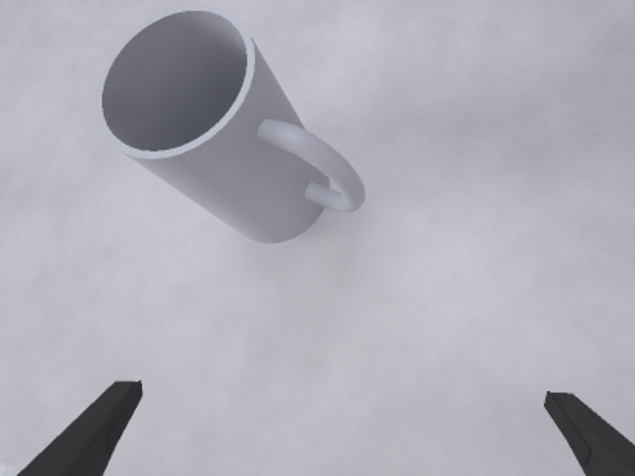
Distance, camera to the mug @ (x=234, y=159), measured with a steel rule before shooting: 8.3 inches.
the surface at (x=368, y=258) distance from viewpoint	11.6 inches.
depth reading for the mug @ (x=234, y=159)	8.3 inches.
